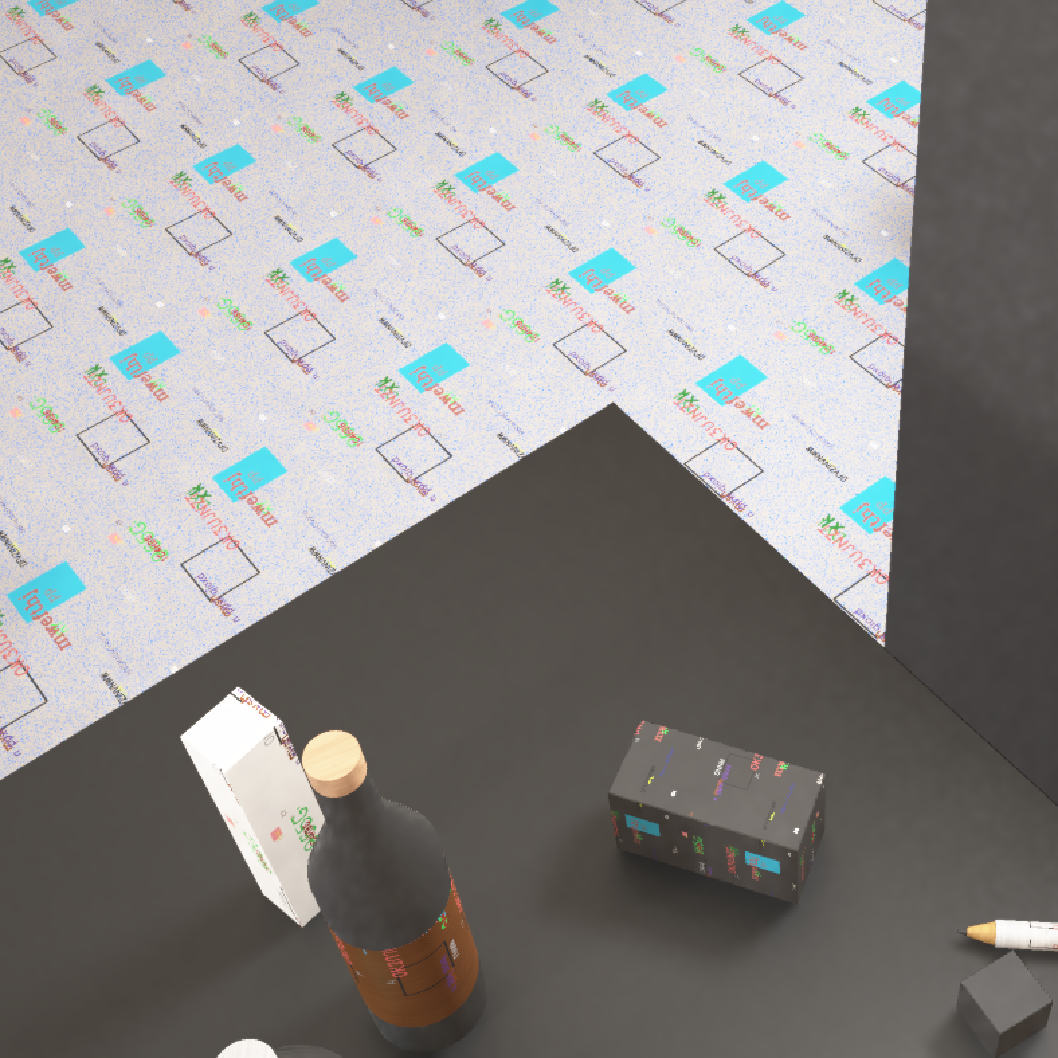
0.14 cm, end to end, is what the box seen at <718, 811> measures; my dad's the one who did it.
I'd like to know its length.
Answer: That 0.14 cm doesn't fit this picture. I'd estimate 0.14 meters.
